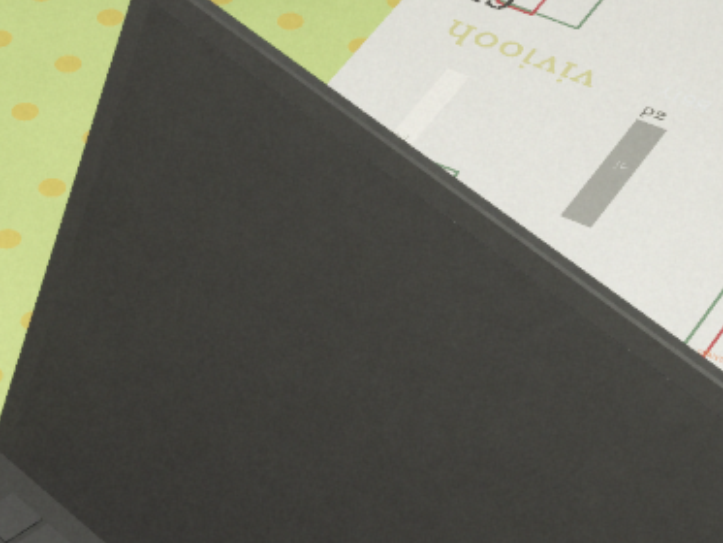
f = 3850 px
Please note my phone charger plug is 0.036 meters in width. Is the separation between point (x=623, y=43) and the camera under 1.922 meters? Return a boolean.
True
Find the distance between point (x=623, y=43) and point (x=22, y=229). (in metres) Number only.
0.253
